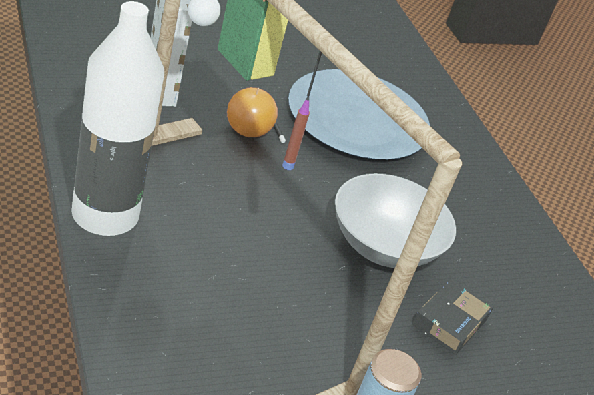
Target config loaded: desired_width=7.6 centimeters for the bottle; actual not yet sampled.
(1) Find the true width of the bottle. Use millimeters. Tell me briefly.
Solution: My estimate is 86 millimetres.
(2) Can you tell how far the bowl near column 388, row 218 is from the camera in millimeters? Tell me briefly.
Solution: 1354 millimetres or so.
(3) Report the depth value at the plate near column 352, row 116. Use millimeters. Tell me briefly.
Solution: It's about 1538 millimetres away.
